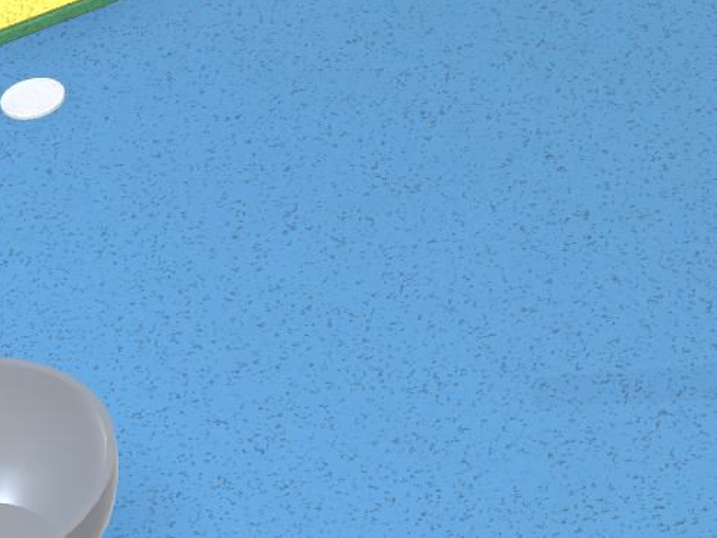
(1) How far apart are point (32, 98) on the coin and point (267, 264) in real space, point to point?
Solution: about 155mm
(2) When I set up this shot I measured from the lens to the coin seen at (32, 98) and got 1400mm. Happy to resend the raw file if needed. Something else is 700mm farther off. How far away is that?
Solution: 2100mm
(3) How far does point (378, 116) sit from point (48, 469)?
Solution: about 236mm
